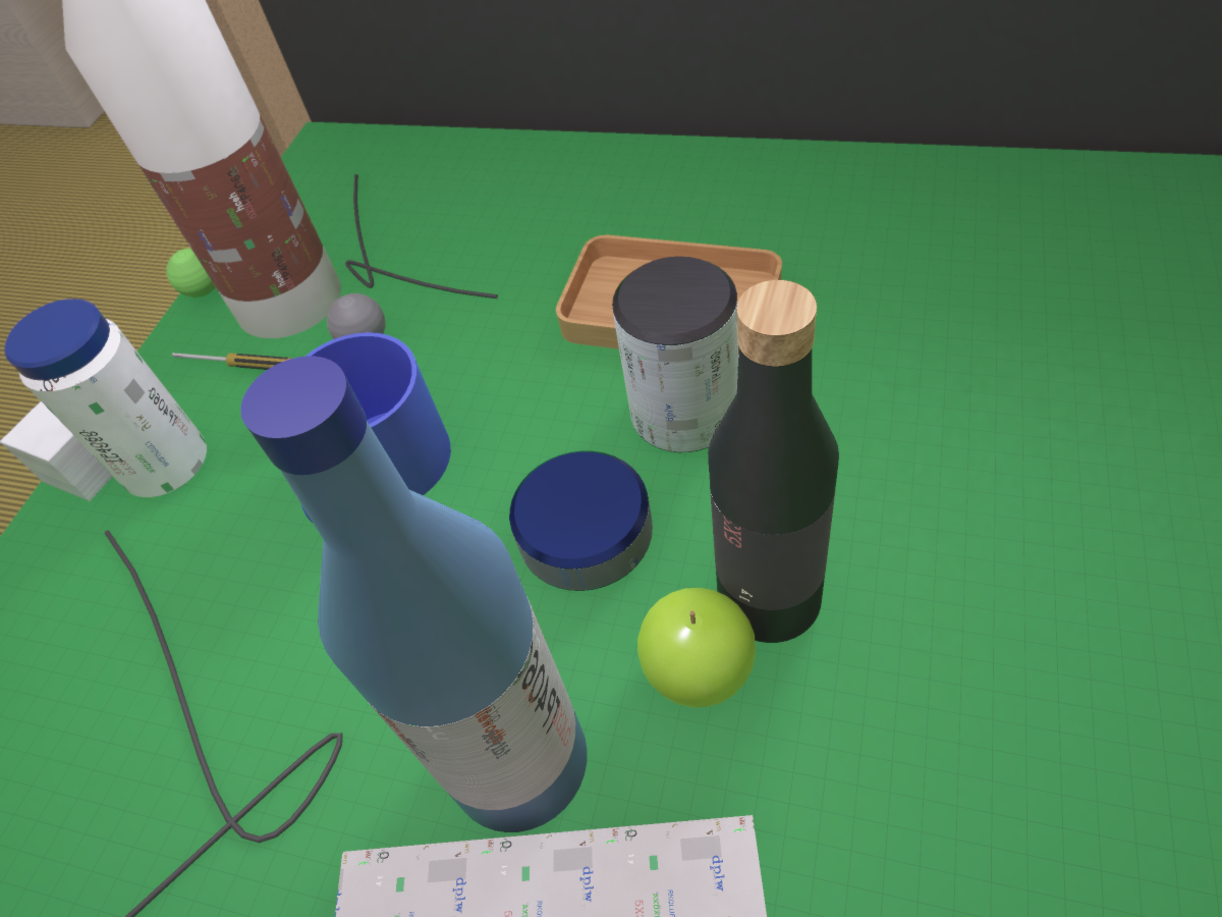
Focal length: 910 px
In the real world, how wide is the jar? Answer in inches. 2.4in.
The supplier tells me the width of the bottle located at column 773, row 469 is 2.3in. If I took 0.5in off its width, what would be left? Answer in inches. 1.8in.
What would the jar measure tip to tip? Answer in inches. 5.6in.
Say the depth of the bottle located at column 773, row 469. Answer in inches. 15.6in.
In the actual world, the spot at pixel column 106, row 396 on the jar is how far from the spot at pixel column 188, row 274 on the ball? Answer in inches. 8.3in.
